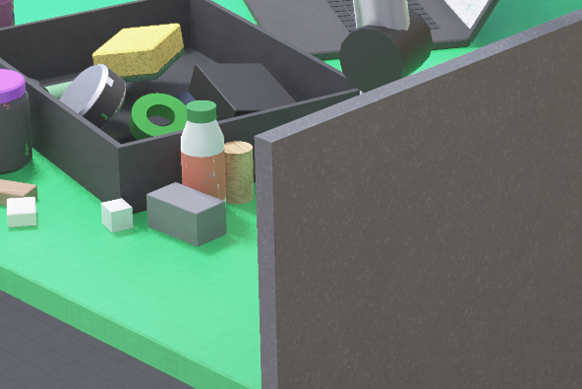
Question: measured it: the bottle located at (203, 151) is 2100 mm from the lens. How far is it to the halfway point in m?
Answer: 1.05 m

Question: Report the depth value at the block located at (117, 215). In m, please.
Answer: around 2.1 m

